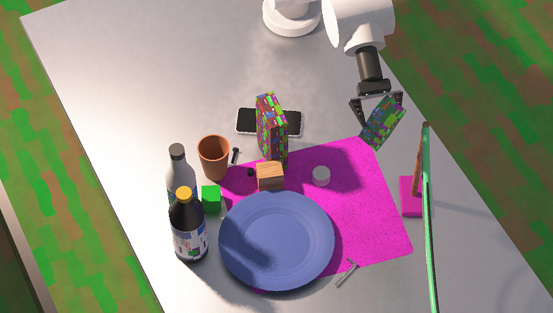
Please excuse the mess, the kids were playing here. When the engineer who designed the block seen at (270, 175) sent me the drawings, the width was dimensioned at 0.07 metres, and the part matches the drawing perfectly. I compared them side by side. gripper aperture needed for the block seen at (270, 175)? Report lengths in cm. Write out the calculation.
Physical size = 7.0 cm (as stated)
There's nothing to calculate: the width is 7.0 cm.
